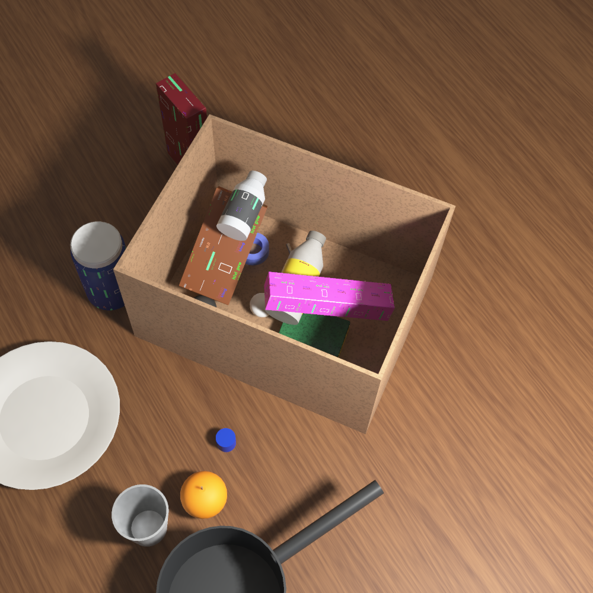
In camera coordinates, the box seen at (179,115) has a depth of 1.43 m.
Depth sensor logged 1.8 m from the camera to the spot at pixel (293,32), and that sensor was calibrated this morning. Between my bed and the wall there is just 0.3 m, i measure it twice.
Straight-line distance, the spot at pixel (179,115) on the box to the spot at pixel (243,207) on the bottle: 0.22 m.
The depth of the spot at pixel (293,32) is 1.8 m.
